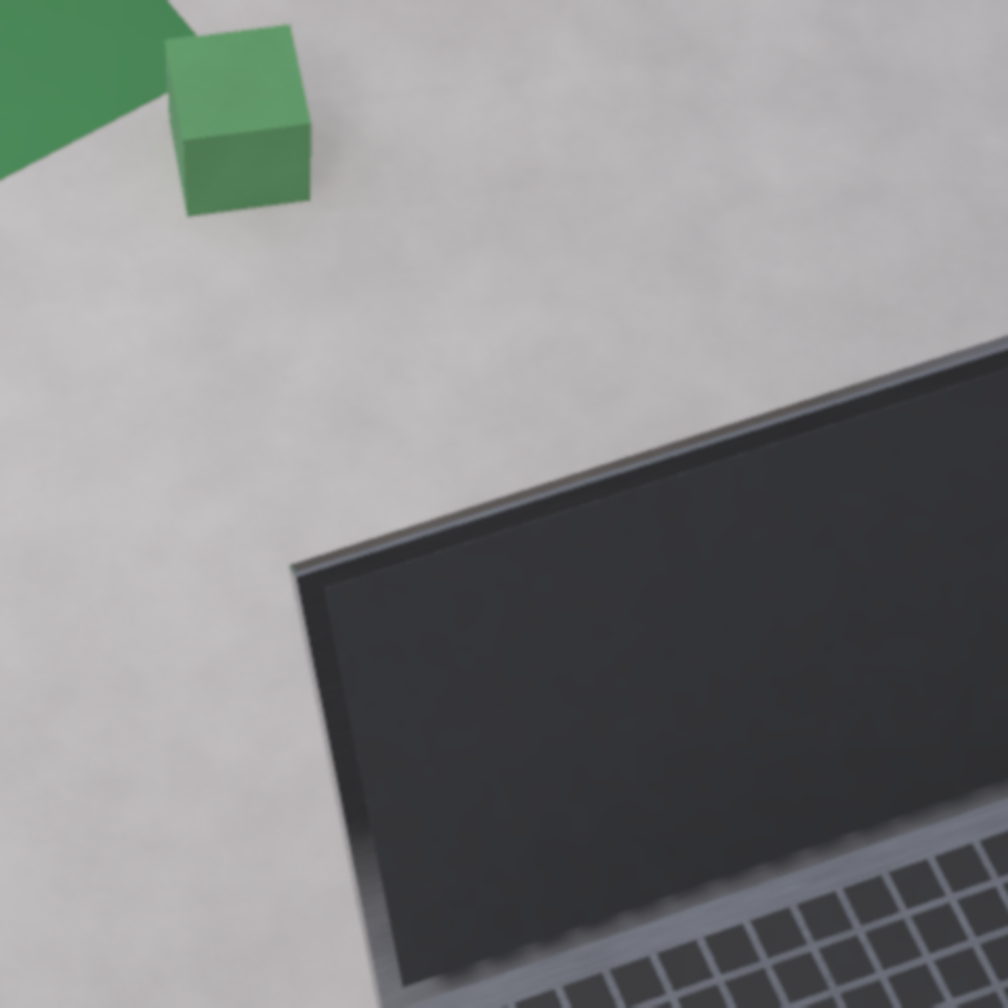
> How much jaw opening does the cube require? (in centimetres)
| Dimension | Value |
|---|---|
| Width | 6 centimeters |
6
